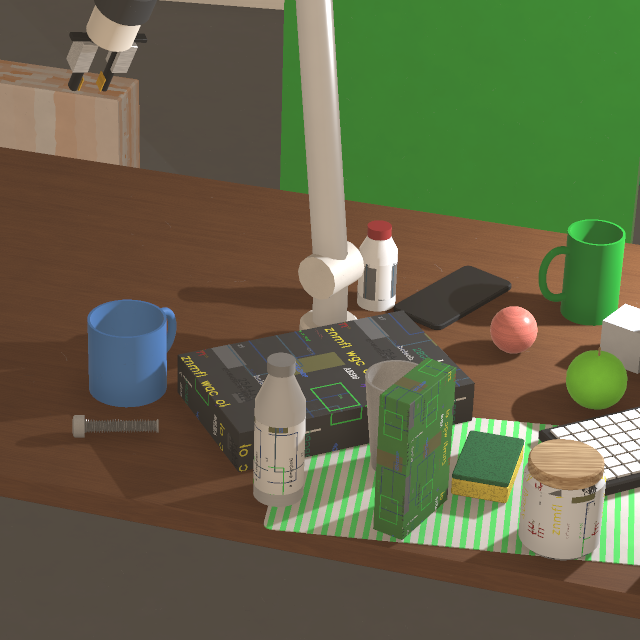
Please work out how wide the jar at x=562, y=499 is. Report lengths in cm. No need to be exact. 8
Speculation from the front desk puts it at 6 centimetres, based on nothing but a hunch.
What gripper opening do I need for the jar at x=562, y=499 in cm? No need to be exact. 8
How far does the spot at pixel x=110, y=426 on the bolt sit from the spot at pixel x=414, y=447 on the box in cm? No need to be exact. 39
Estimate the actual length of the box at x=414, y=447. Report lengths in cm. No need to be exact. 18
